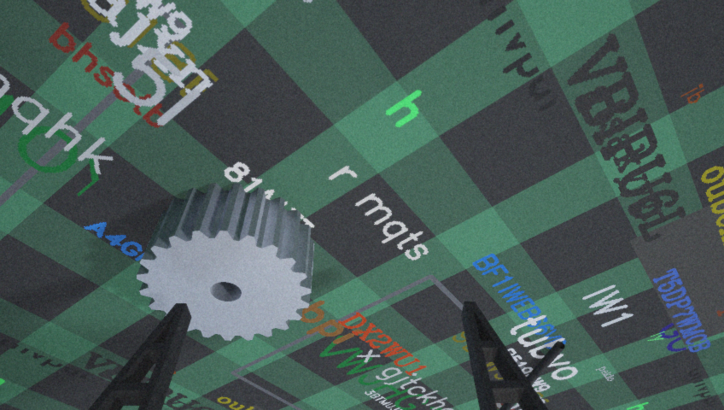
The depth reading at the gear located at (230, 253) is 5 in.
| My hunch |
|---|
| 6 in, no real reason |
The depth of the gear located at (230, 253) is 5 in.
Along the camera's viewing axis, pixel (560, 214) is 6 in out.
